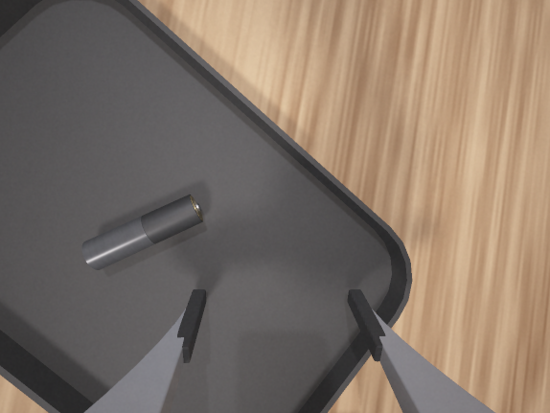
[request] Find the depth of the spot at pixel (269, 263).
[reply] 138 mm
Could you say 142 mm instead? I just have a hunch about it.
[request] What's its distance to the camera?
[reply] 138 mm
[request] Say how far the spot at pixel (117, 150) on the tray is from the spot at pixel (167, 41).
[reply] 58 mm
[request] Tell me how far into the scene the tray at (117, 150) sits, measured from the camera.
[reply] 129 mm
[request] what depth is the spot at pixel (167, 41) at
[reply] 129 mm
